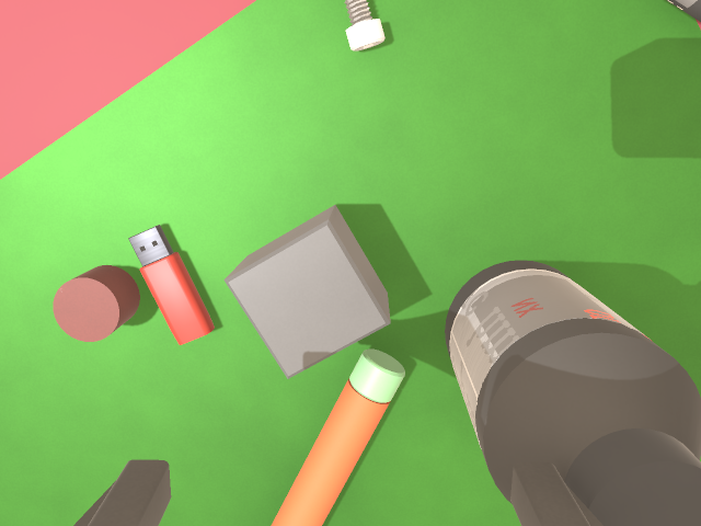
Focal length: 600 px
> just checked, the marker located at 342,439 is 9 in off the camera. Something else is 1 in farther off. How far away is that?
10 in
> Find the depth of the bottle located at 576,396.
5.5 in
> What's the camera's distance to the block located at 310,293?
7.6 in
